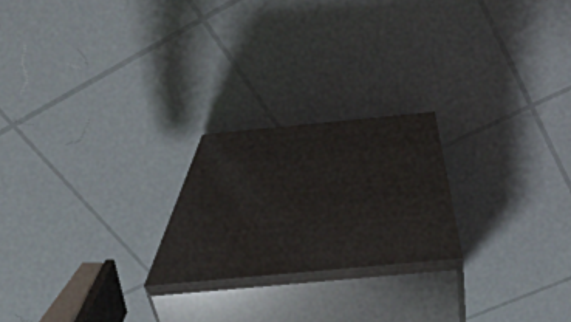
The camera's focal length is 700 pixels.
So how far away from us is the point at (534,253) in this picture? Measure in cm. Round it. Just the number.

17

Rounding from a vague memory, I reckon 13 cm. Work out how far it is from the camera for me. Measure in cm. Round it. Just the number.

17

